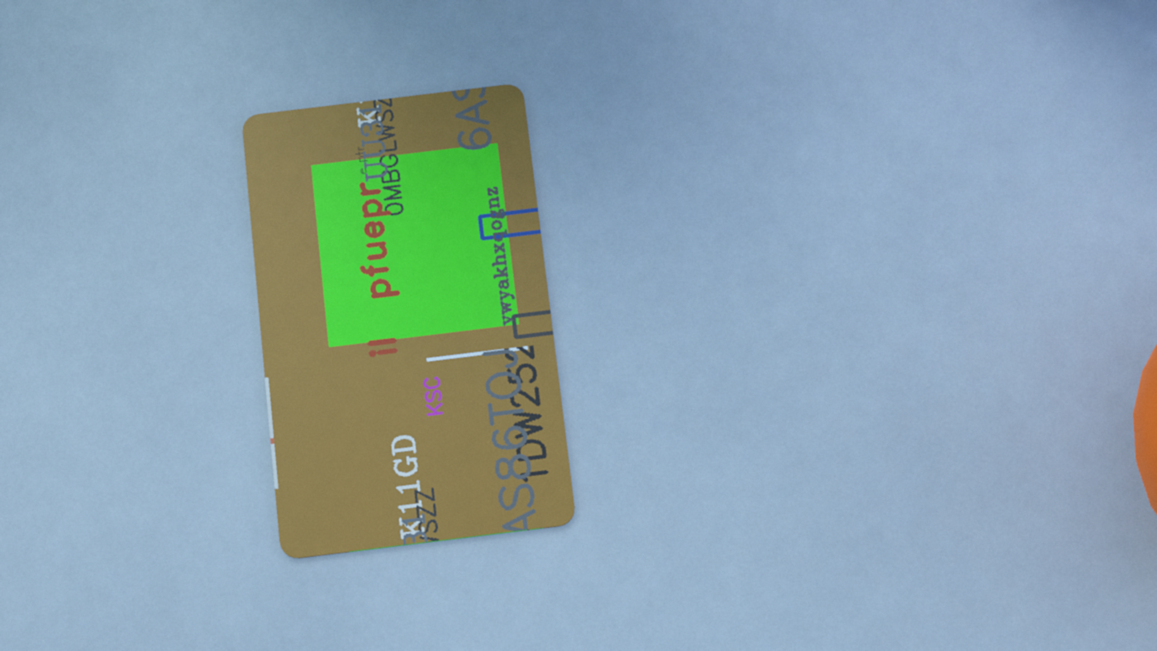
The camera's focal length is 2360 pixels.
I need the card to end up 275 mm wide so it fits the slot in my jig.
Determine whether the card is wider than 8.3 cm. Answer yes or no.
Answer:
no
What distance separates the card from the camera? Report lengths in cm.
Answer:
Depth: 44 cm.
